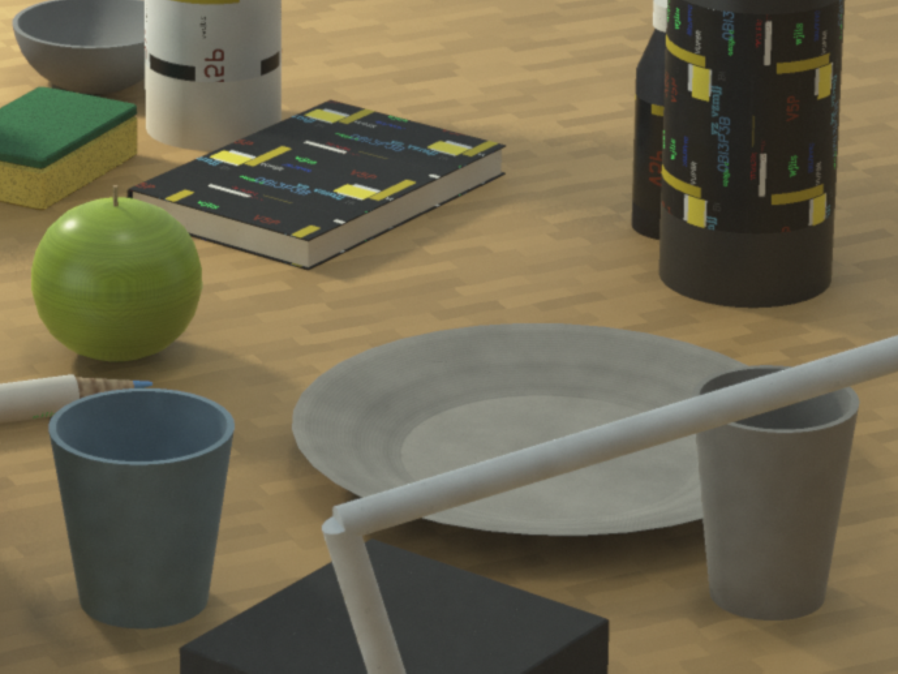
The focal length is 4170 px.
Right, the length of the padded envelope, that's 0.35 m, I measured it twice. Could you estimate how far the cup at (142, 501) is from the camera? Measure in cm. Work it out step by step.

True size ≈ 10.4 cm
Edge pixels: (141, 389), (141, 627)
Apparent size = 627 - 389 = 238 px
Distance = focal length · true size / apparent size = 4170 · 10.4 / 238 = 182.2 cm
